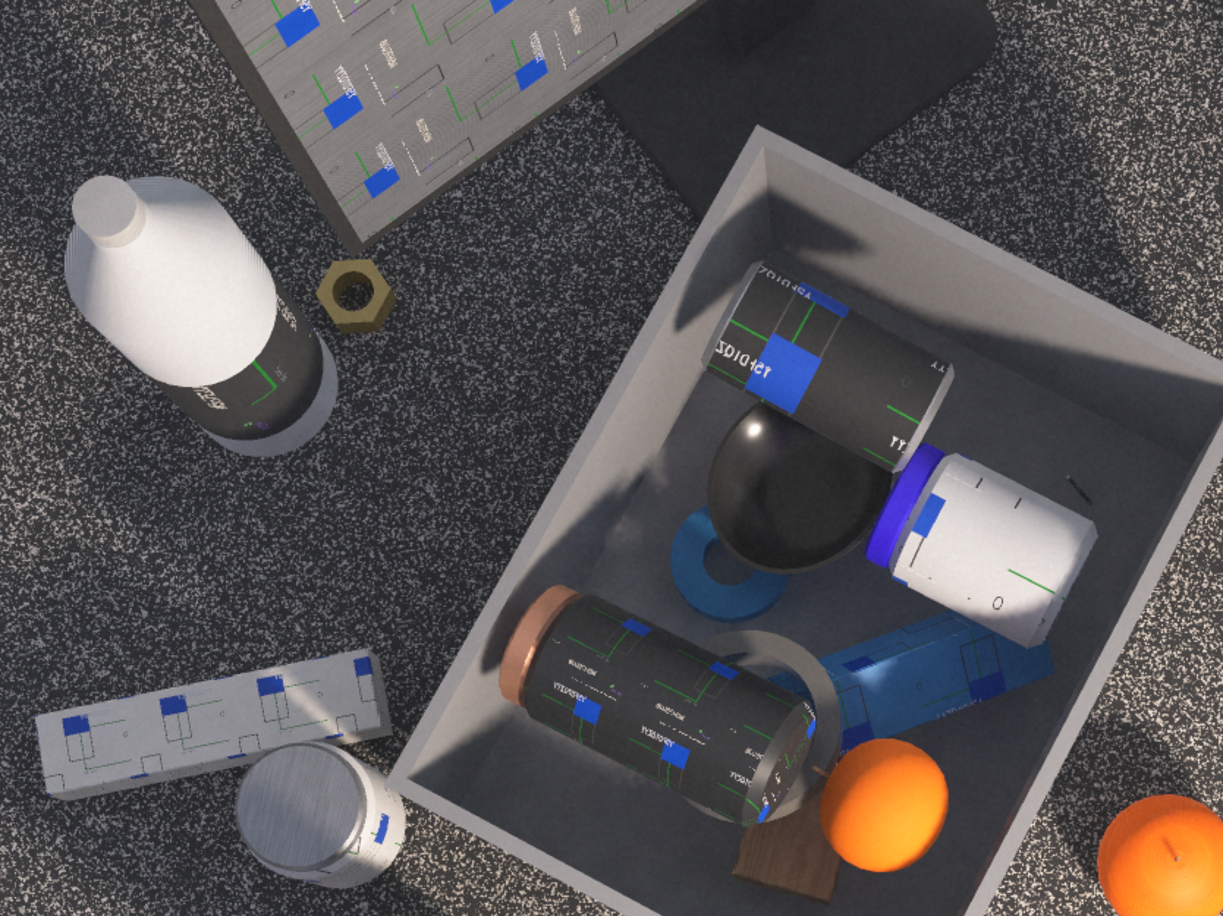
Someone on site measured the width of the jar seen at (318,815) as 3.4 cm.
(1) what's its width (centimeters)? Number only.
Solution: 3.4
